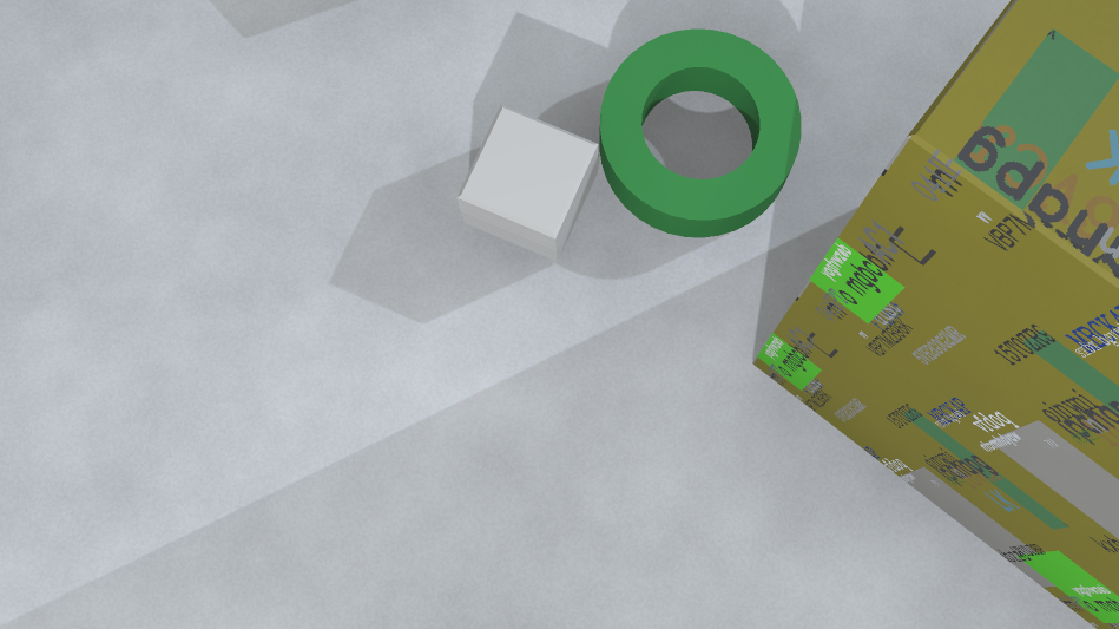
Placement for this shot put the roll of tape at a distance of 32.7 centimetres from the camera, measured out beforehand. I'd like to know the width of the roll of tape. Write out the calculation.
Distance = 32.7 cm, as given
Edges: (603, 95), (791, 170)
Size in pixels = sqrt((791 - 603)**2 + (170 - 95)**2) = 202 px
Focal length ~ 1430 px
Real size = distance * size in pixels / focal length = 32.7 * 202 / 1430 = 4.6 cm
